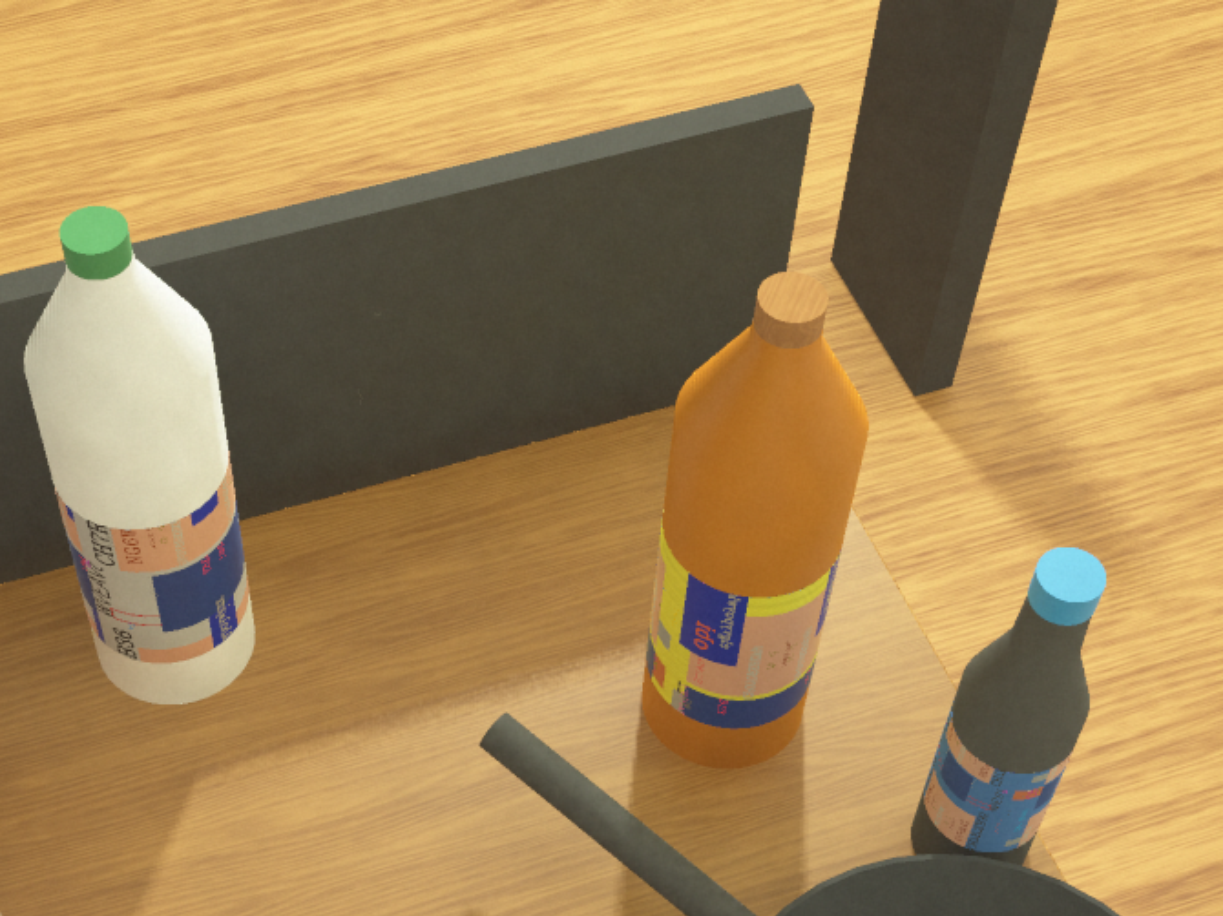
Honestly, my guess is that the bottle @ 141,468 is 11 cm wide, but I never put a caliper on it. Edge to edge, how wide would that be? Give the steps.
Depth ≈ 101.1 cm
Edges: (51, 476), (224, 433)
Span in the image = √((224 − 51)² + (476 − 433)²) = 178 px
Focal length ≈ 2120 px
Real span = depth × span in the image / focal length = 101.1 × 178 / 2120 = 8.5 cm
